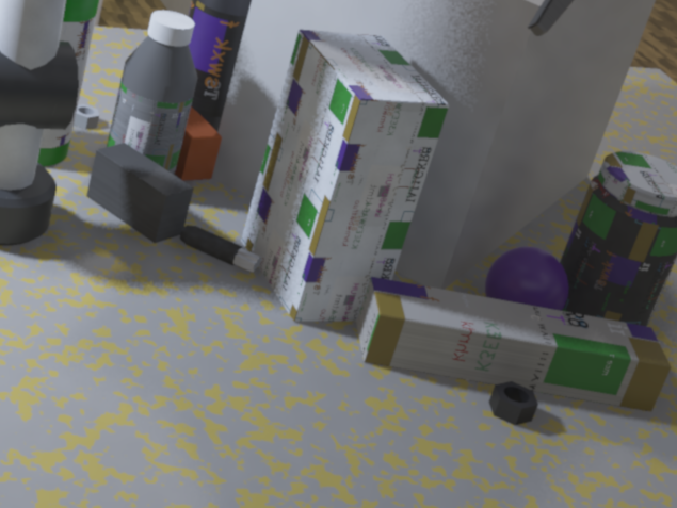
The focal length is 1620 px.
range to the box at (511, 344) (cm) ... 103.6
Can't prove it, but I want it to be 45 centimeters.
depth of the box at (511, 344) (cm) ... 103.6
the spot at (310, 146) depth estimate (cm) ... 103.3
